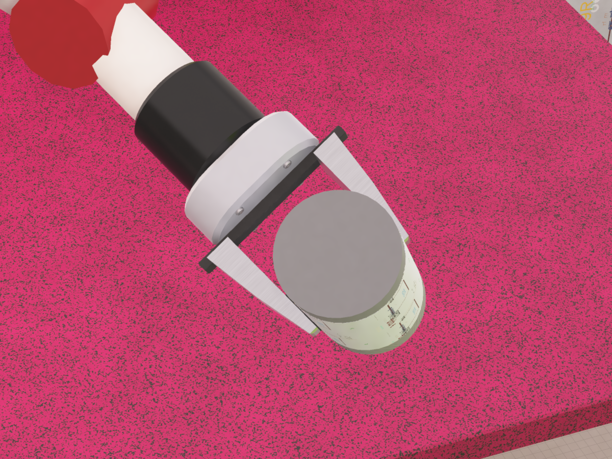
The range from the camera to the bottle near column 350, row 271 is 705 millimetres.
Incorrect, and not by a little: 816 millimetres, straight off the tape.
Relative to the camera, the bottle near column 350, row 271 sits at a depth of 816 millimetres.
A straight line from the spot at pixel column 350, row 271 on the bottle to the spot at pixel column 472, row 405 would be 577 millimetres long.
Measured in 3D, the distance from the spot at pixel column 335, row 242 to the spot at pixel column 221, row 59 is 1009 millimetres.
